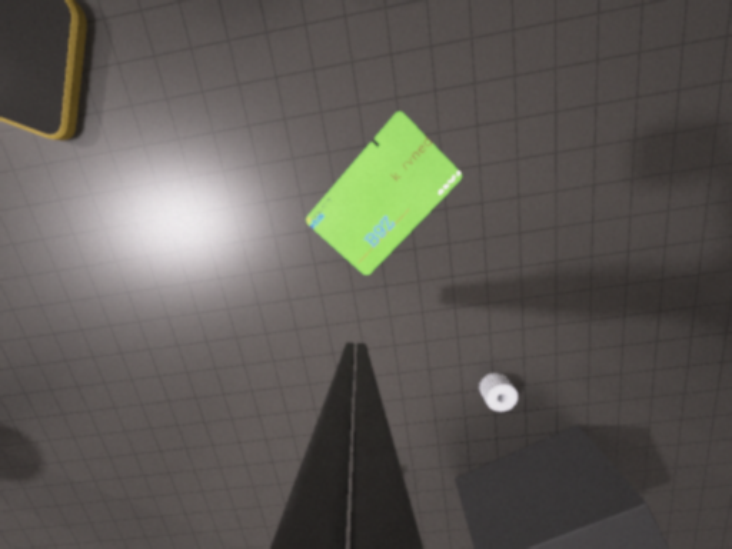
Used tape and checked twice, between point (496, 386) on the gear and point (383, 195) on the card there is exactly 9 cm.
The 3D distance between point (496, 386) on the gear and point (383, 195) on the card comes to 9 cm.
